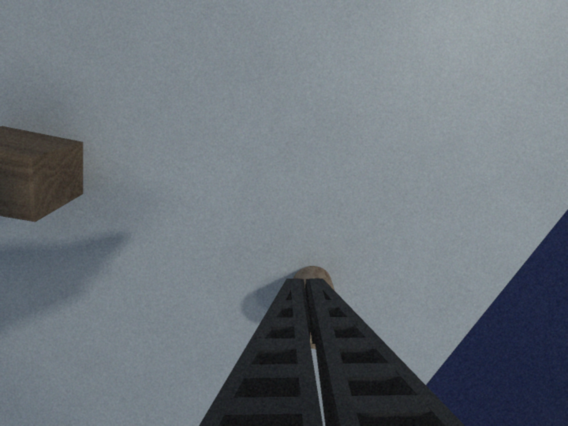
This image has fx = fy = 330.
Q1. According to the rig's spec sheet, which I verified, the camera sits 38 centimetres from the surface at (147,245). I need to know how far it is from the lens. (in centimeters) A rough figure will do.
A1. 38 centimetres

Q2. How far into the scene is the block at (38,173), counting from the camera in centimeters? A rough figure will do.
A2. 27 centimetres

